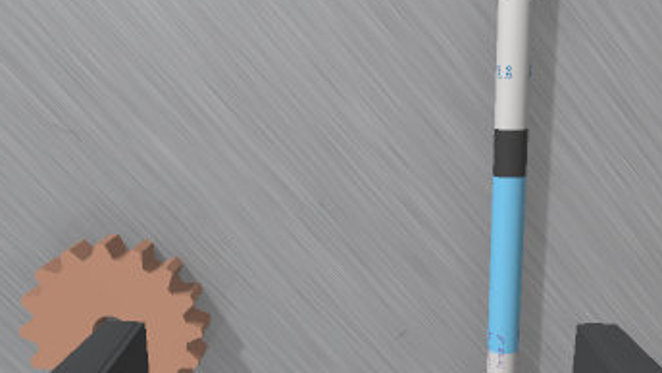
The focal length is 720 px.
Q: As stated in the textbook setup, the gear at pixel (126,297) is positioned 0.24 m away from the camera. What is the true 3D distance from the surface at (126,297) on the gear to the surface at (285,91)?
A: 0.086 m
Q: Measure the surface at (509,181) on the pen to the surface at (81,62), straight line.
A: 0.141 m
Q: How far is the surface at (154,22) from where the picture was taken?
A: 0.234 m
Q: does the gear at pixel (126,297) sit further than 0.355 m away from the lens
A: no
